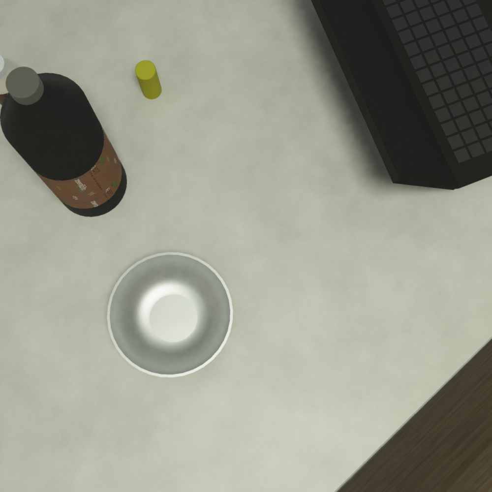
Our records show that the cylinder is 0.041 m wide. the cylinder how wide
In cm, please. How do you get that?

Real size ≈ 4.1 cm (given)
There's nothing to calculate: the width is 4.1 cm.
